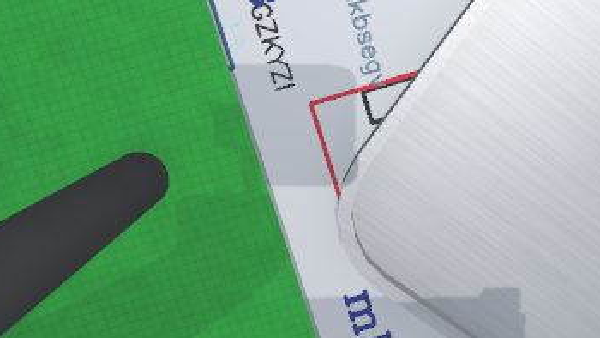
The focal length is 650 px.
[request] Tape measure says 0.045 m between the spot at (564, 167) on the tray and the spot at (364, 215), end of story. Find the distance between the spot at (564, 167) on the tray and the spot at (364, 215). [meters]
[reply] 0.045 m
